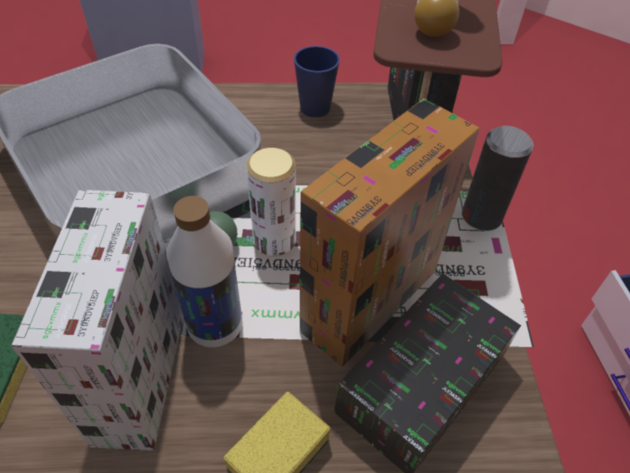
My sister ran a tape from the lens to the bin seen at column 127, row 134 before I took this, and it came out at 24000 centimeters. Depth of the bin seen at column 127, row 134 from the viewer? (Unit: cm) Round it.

I think there's been a mix-up: it looks like 83 centimeters, not 24000 centimeters.

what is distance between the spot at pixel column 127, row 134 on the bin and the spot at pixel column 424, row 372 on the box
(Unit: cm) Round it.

55 centimeters

